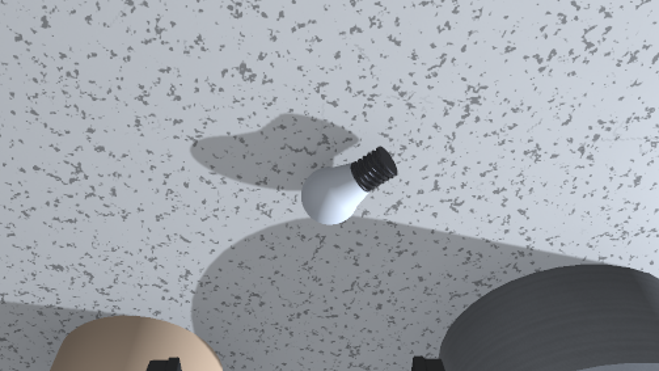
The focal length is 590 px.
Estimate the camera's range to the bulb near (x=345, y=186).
200 mm
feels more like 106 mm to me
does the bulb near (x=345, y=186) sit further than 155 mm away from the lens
yep
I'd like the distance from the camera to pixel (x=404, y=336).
273 mm
